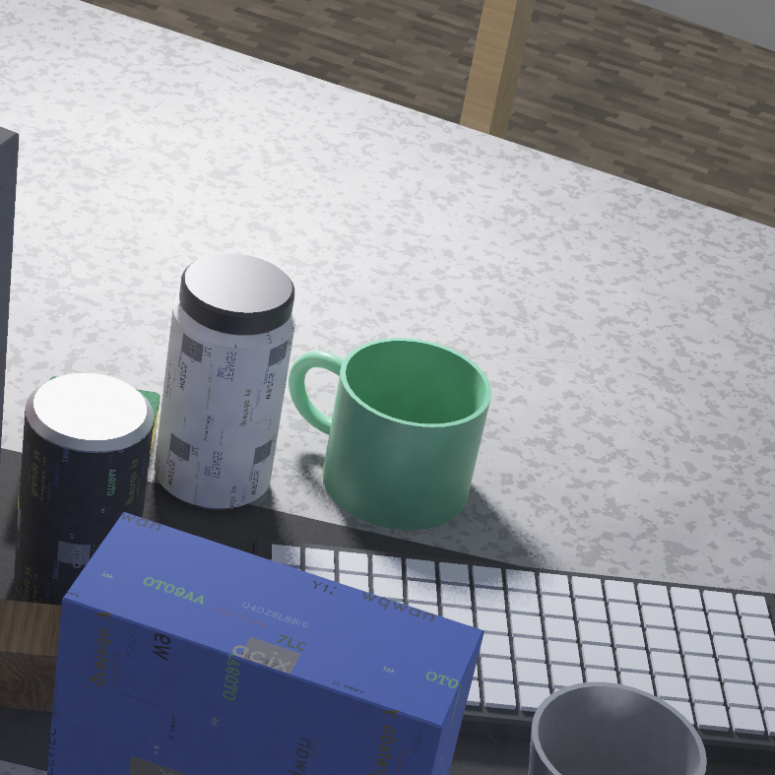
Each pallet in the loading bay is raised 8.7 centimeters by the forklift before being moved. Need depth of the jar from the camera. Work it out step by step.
Real size ≈ 6.7 cm
Edge pixels: (165, 374), (285, 388)
Apparent size = √((285 - 165)² + (388 - 374)²) = 121 px
Focal length ≈ 2110 px
Distance = focal length × real size / apparent size = 2110 × 6.7 / 121 = 116.8 cm
